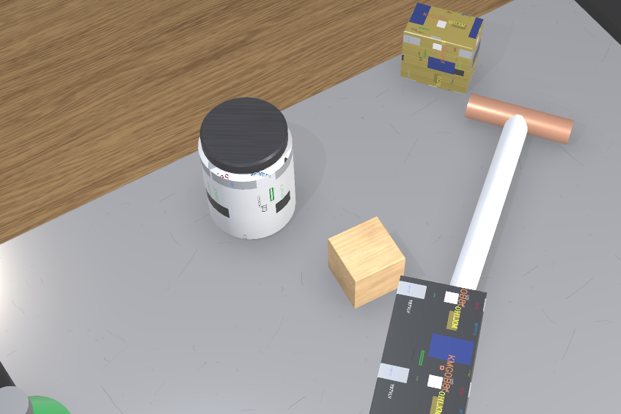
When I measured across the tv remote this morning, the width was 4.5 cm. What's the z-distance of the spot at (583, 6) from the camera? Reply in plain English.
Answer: I'd estimate 129.8 cm.
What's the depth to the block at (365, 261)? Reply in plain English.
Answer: That's 96.5 cm.
